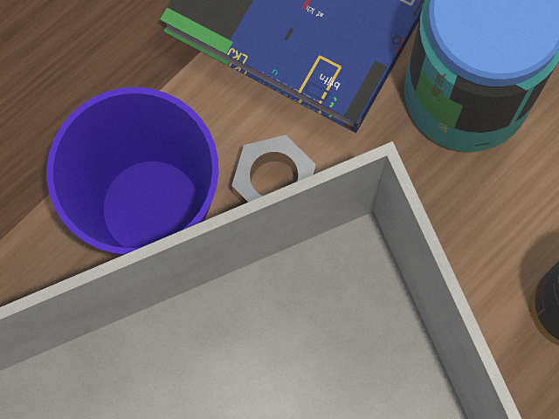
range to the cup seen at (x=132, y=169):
73.2cm
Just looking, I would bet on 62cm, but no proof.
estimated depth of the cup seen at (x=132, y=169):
73.2cm
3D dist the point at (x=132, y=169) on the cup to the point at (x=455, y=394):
20.3cm
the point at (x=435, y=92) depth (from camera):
66.2cm
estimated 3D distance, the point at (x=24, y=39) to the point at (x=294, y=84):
15cm
